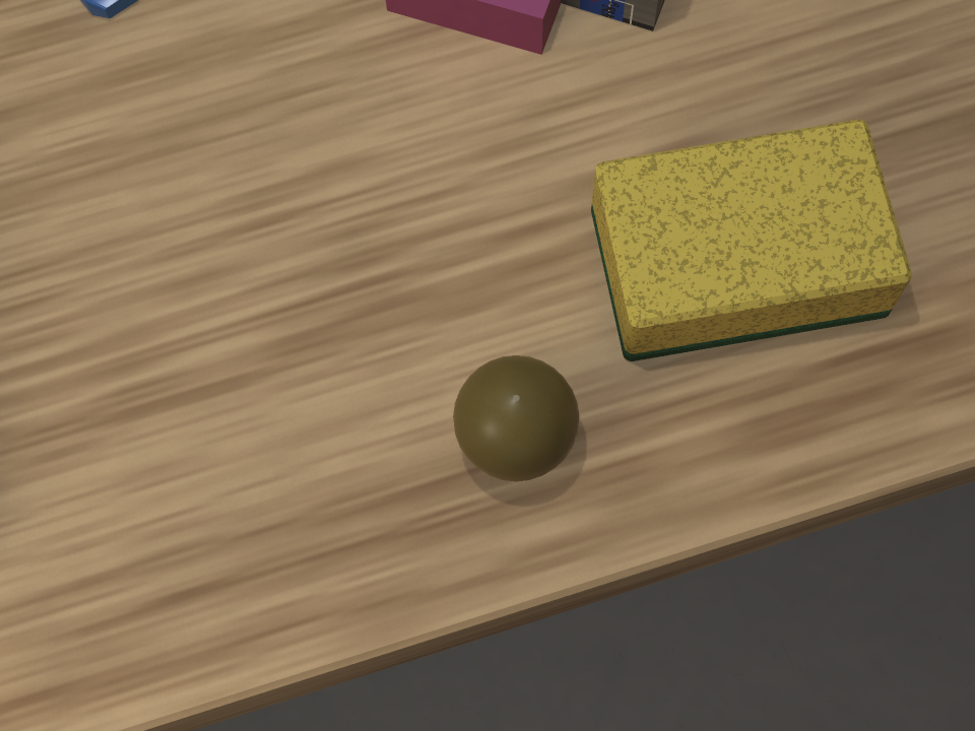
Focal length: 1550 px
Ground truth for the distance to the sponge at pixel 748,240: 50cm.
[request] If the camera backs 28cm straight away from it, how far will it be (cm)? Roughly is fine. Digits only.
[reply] 78
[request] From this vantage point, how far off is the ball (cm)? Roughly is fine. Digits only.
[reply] 47
